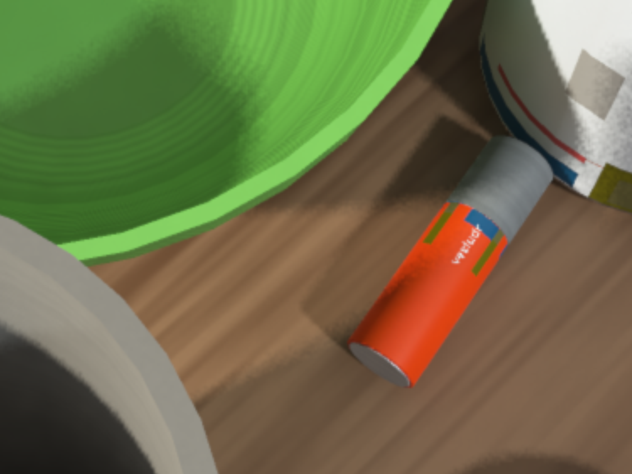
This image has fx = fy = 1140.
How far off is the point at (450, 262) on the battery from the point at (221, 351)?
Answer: roughly 4.6cm
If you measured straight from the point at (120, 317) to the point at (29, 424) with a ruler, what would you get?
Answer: roughly 6.5cm
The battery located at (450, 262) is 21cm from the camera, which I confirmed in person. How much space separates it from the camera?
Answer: 21cm
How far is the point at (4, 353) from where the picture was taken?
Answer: roughly 14.6cm
